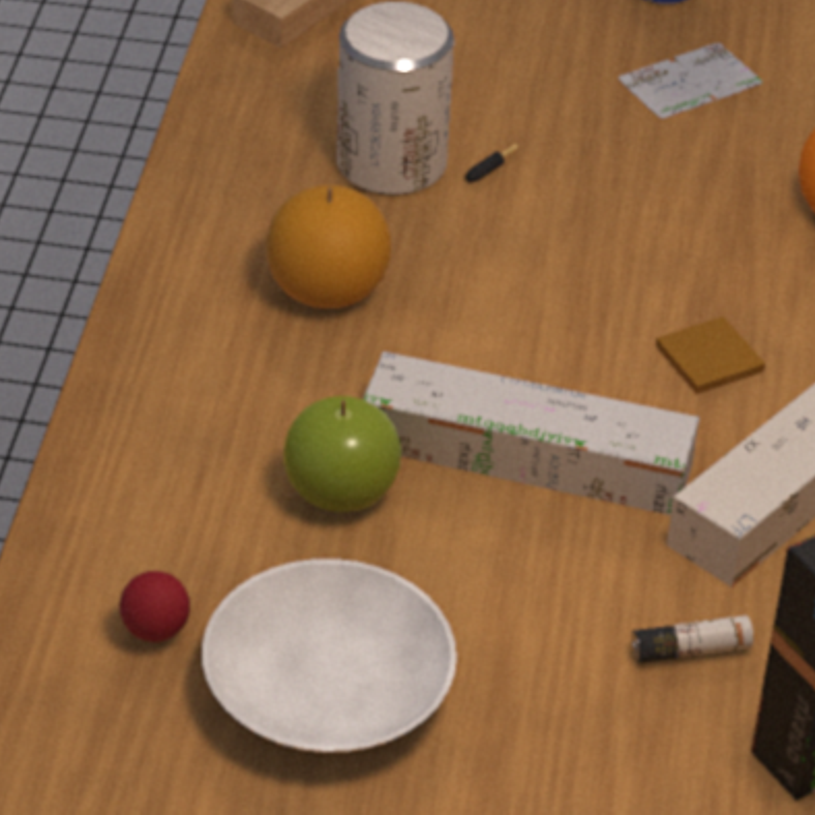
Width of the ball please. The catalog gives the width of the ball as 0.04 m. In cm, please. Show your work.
True span ≈ 4.0 cm (as stated)
Answer: 4.0 cm
